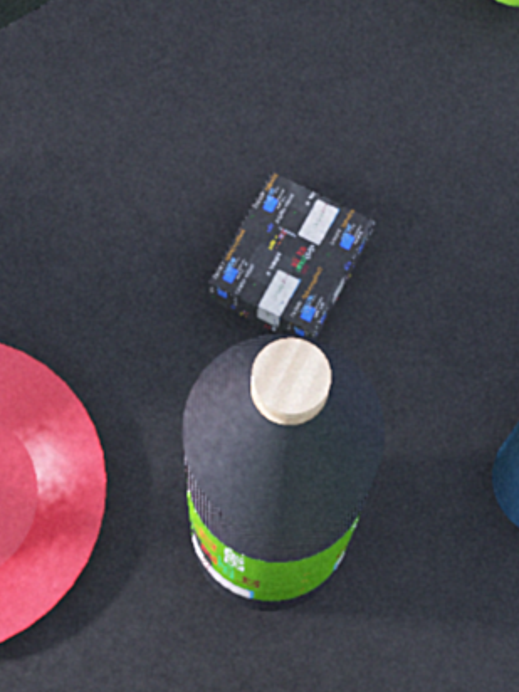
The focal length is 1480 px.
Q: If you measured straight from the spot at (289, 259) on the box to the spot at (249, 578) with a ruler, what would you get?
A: 8.5 inches
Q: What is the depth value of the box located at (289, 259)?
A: 34.9 inches
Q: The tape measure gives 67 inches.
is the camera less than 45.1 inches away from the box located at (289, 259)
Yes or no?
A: no
